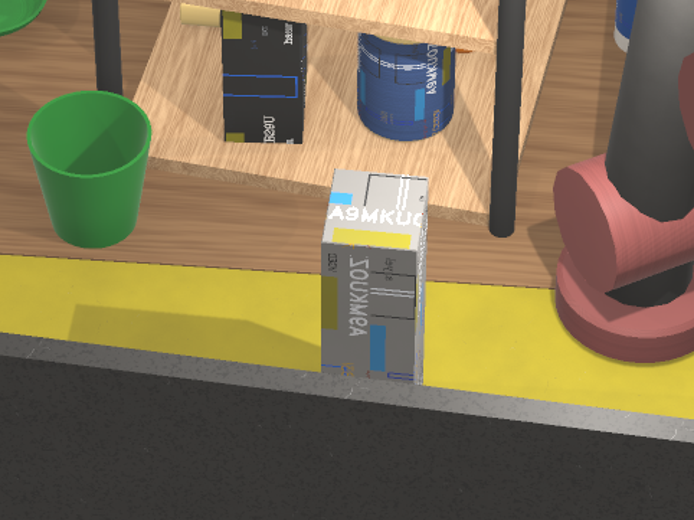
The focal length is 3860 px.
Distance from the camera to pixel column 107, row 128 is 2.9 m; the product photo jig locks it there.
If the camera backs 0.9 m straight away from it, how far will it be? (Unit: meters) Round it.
3.8

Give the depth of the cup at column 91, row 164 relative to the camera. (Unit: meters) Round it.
2.9

